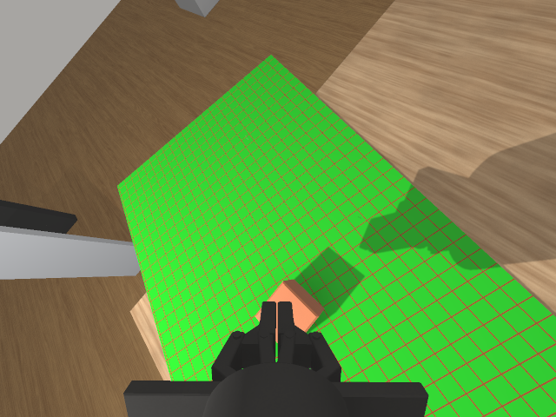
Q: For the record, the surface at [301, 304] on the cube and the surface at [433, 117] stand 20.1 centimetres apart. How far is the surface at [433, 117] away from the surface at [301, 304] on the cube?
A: The Euclidean distance from the surface at [301, 304] on the cube to the surface at [433, 117] measures 20.1 centimetres.
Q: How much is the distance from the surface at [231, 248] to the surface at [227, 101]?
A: The vector from the surface at [231, 248] to the surface at [227, 101] has a length of 19.8 centimetres.
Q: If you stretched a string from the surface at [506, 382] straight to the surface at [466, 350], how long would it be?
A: The segment joining the surface at [506, 382] and the surface at [466, 350] has a length of 2.3 centimetres.
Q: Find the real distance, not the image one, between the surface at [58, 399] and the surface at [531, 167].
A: As the crow flies, the surface at [58, 399] to the surface at [531, 167] is 218.1 centimetres.
